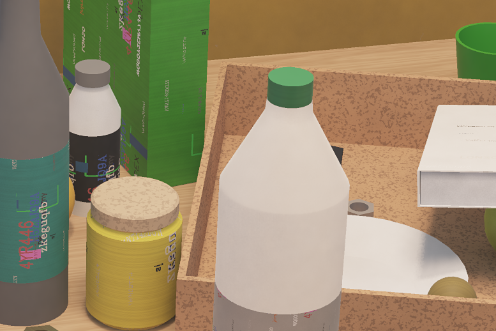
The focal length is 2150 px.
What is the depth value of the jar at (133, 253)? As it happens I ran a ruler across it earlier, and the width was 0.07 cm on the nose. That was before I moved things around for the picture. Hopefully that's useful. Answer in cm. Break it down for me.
0.07 cm can't be right, so I'll go by the picture.
Actual size: about 7.5 cm
Endpoints: (86, 253), (180, 254)
Apparent size = sqrt((180 - 86)^2 + (254 - 253)^2) = 94 px
Distance from the camera = focal length * actual size / apparent size = 2150 * 7.5 / 94 = 171.5 cm
